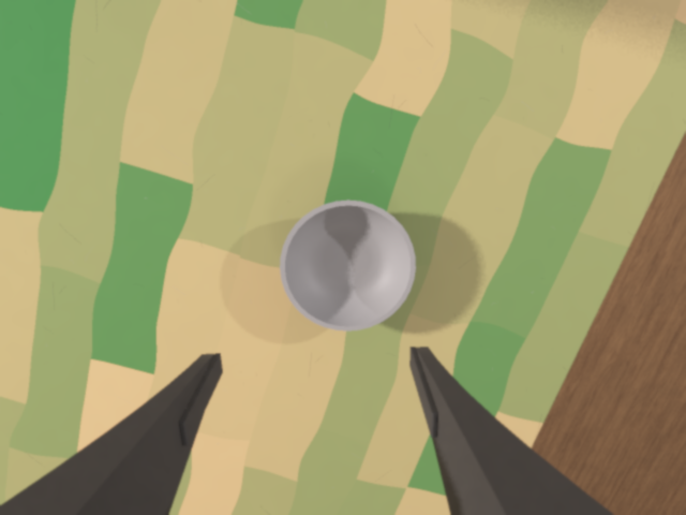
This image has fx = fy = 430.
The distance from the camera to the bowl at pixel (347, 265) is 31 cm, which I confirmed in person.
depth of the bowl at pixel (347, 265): 31 cm.
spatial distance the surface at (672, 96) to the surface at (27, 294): 47 cm.
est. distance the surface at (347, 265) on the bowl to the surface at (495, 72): 16 cm.
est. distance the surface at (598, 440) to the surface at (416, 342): 134 cm.
